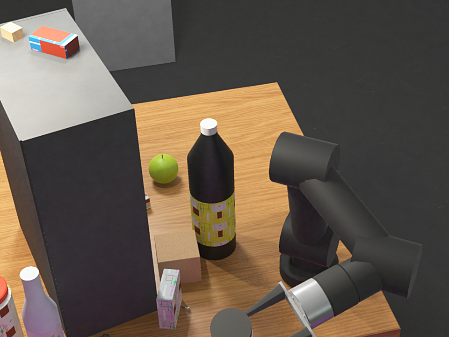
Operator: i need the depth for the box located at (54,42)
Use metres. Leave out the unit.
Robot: 1.3
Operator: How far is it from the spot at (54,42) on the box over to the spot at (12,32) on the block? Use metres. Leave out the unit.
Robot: 0.1
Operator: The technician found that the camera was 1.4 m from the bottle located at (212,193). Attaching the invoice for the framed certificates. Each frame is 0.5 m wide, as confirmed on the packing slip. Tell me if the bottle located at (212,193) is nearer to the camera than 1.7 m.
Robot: yes
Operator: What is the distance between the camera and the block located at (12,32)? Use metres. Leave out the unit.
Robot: 1.3
